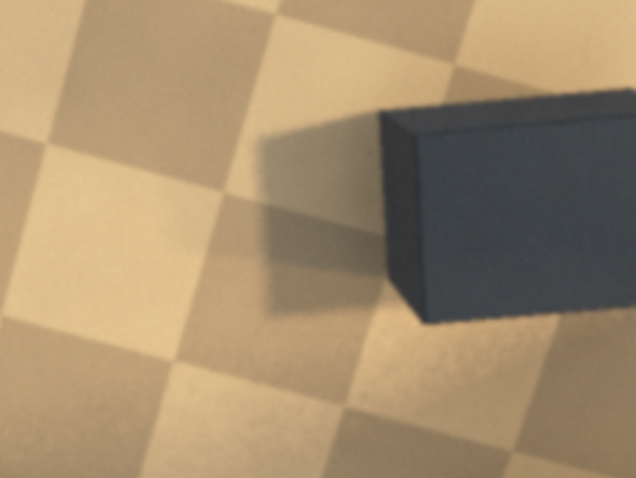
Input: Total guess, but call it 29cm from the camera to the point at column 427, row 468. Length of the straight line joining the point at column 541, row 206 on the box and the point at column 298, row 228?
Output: 7.1cm
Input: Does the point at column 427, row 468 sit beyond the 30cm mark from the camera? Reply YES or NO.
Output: YES
